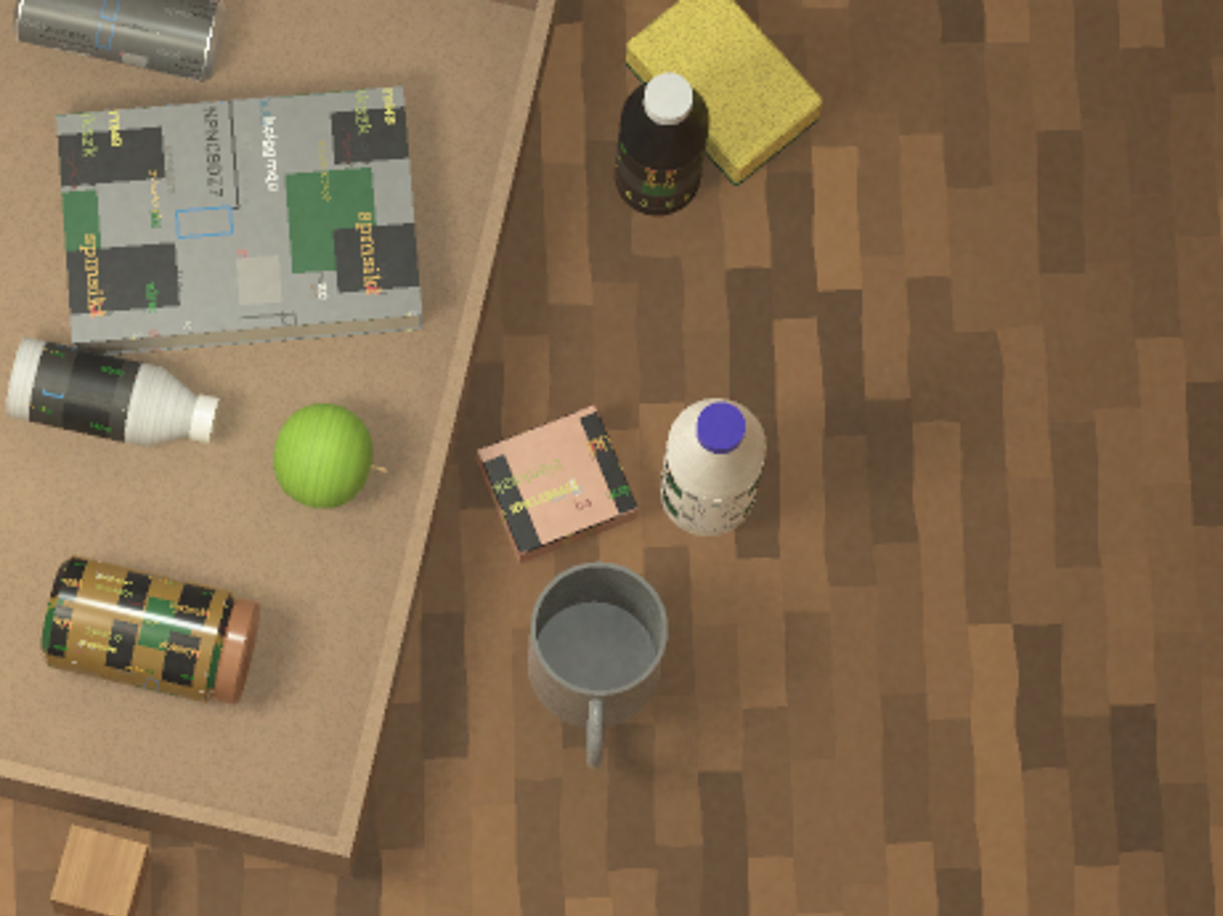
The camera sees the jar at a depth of 3.6 m.
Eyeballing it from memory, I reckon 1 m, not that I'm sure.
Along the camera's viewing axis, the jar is 3.6 m out.
